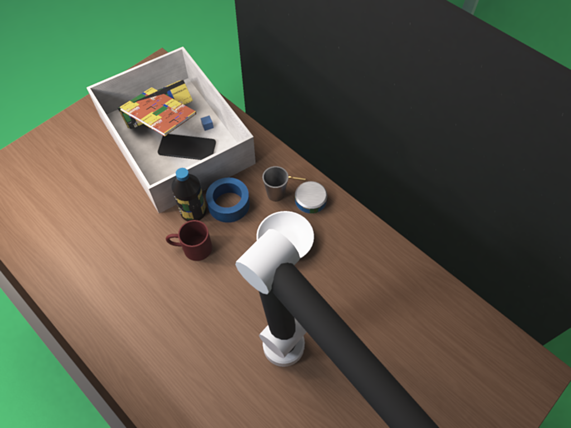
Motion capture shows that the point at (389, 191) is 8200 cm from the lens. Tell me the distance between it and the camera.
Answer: Roughly 187.4 cm. The 8200 cm figure must have the wrong number or unit.
